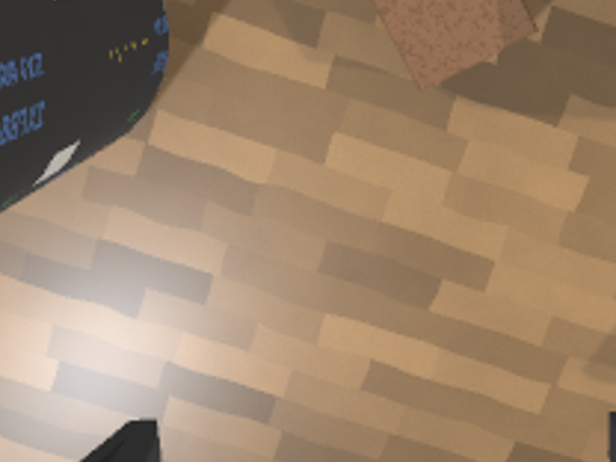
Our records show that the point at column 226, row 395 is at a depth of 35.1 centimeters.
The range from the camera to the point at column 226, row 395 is 35.1 centimeters.
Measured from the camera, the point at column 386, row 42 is 29.8 centimeters away.
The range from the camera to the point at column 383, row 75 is 30.2 centimeters.
